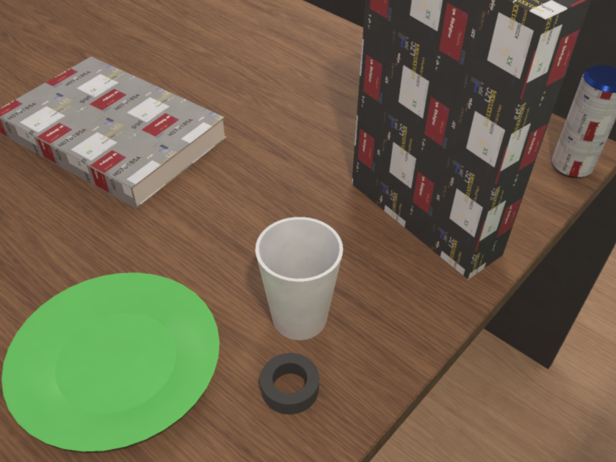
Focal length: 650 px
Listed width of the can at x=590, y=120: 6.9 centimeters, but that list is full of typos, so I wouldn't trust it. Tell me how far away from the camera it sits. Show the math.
Real size: about 5.1 cm
Edge pixels: (569, 113), (610, 129)
Apparent size = sqrt((610 - 569)^2 + (129 - 113)^2) = 44 px
Distance from the camera = focal length * real size / apparent size = 650 * 5.1 / 44 = 75.3 cm
